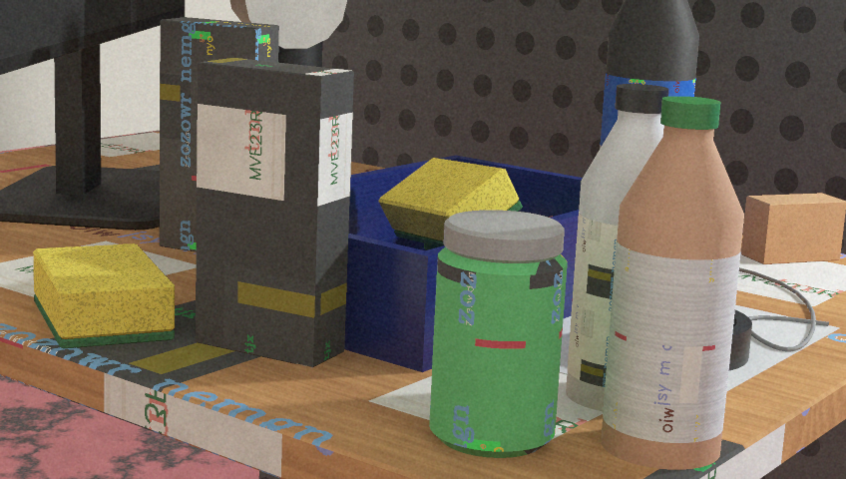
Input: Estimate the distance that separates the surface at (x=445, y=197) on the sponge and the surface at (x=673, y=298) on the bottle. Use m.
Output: 0.325 m
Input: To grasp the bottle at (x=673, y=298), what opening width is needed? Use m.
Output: 0.064 m
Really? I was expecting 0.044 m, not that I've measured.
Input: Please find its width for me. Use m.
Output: 0.064 m
